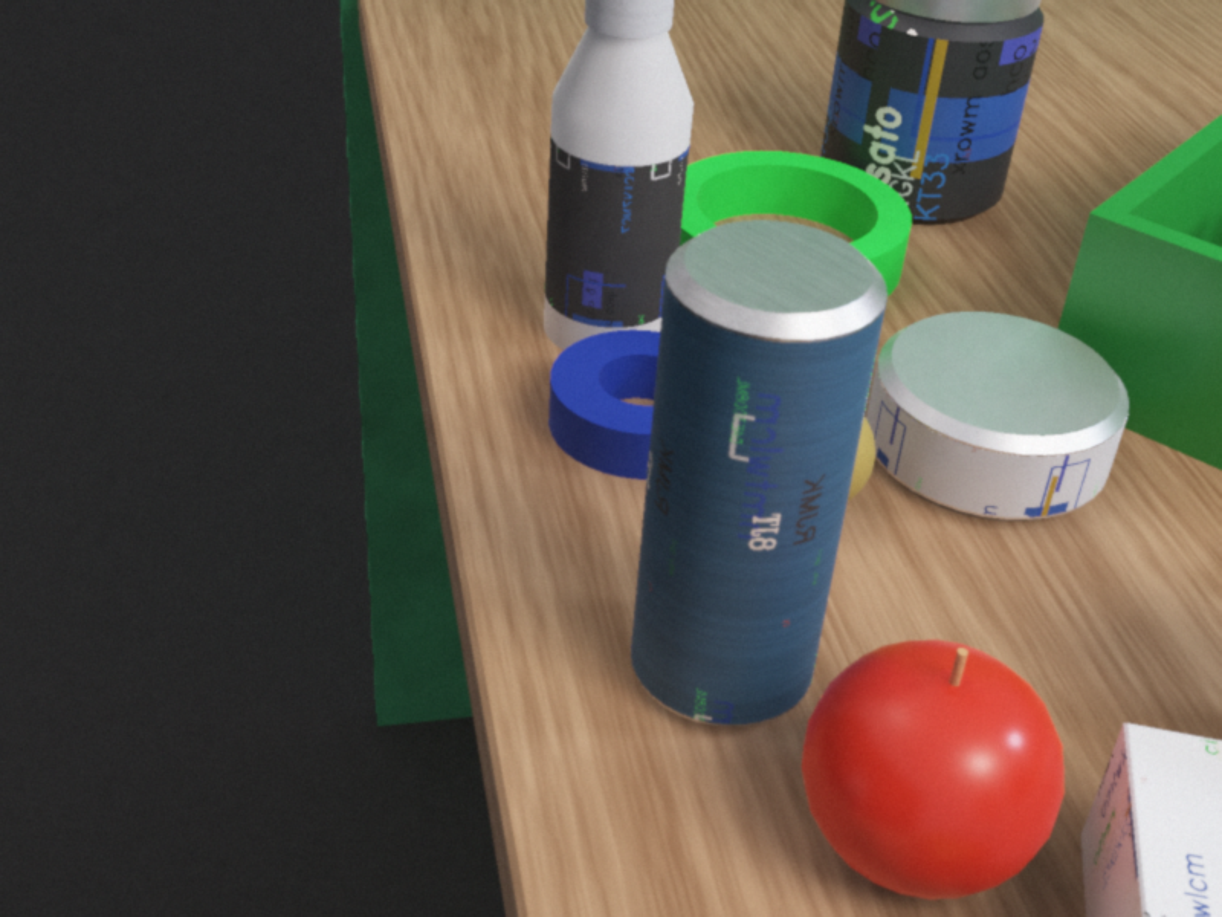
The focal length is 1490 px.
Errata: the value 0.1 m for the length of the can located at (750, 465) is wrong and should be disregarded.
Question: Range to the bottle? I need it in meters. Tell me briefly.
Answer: 0.51 m, roughly.

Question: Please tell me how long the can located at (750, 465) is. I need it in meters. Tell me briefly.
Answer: It's 0.14 m long.

